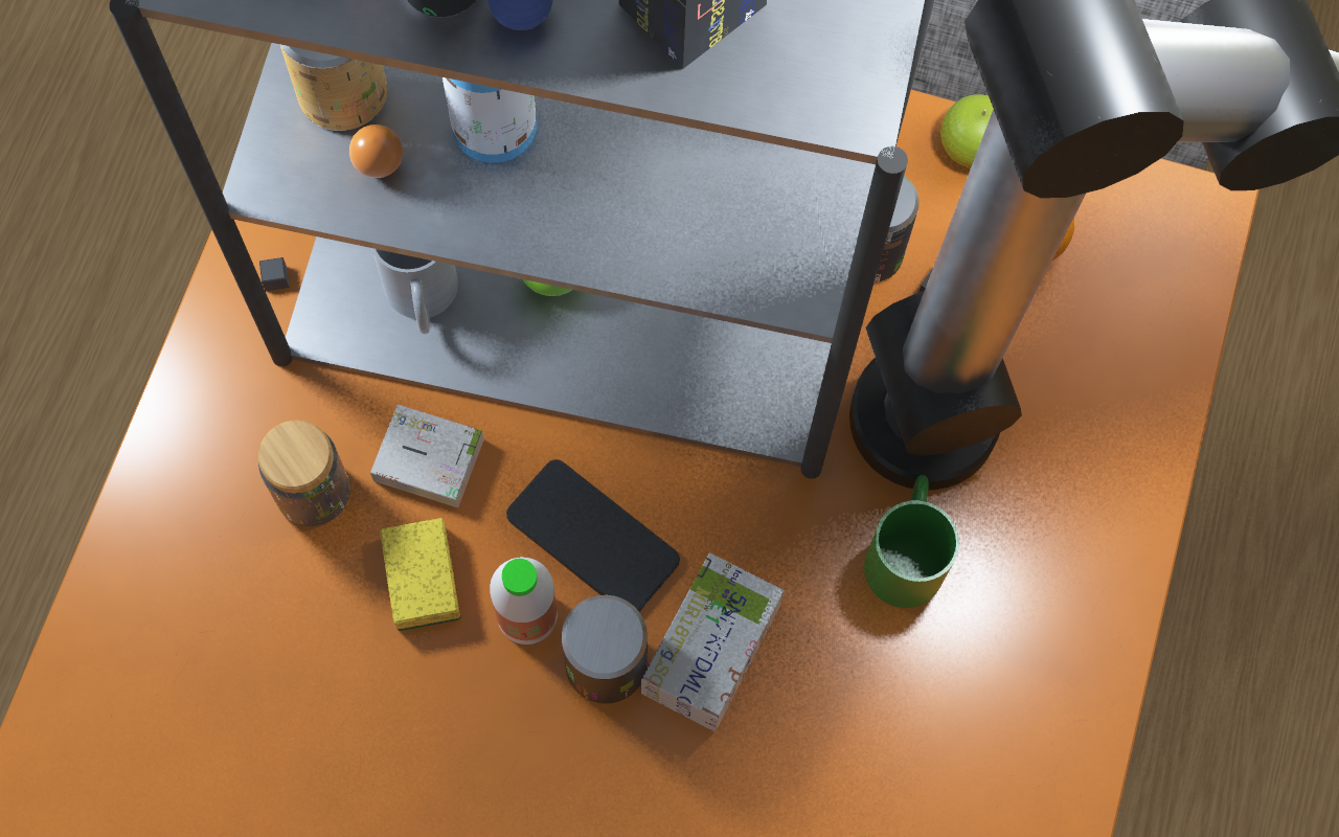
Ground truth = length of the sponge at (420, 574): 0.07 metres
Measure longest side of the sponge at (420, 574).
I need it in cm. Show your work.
Physical span = 7.0 cm (given)
Answer: 7.0 cm
